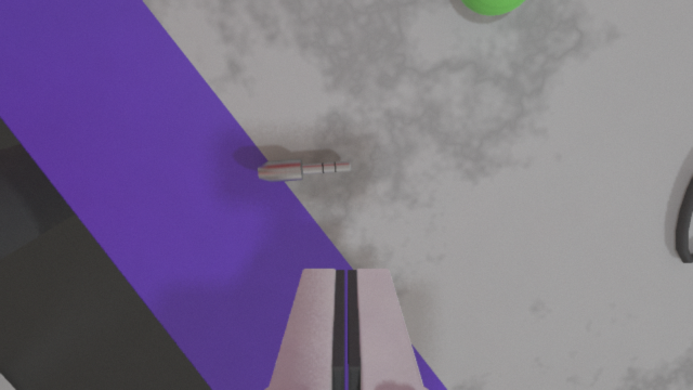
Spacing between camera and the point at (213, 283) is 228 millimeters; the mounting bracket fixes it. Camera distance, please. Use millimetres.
228
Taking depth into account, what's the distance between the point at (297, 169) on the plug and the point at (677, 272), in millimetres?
190
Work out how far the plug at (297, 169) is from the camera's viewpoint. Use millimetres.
201
